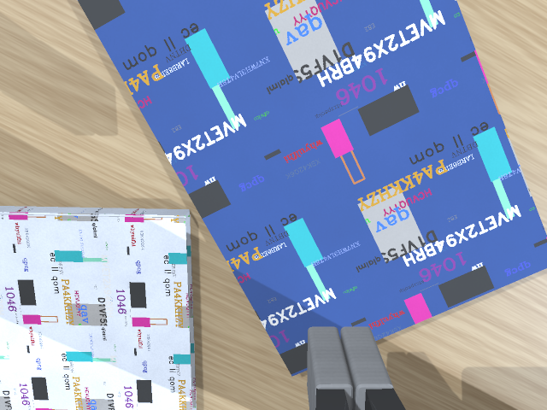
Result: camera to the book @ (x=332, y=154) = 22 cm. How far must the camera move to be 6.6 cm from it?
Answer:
15.4 cm
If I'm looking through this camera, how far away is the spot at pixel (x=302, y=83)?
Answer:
about 21.2 cm
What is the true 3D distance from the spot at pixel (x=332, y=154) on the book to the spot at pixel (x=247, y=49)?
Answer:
about 5.9 cm
